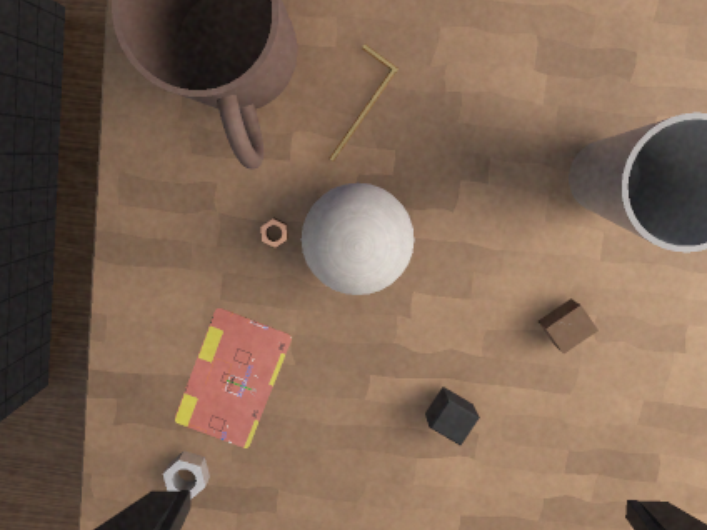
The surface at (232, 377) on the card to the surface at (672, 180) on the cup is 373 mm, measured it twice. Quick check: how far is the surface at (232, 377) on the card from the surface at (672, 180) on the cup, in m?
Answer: 0.373
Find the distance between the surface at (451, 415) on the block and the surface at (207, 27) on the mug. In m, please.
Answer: 0.357
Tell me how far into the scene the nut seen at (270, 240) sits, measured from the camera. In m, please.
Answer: 0.495
